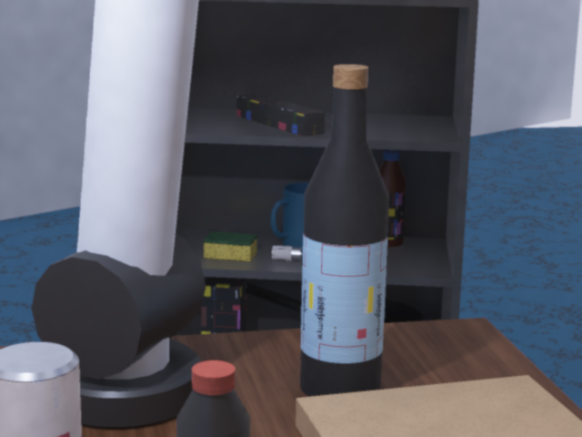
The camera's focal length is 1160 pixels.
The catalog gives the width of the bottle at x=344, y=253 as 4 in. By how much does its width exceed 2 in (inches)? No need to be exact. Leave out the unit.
2
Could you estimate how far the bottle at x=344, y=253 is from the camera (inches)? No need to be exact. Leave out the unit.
55
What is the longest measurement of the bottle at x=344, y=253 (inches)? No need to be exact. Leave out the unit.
16
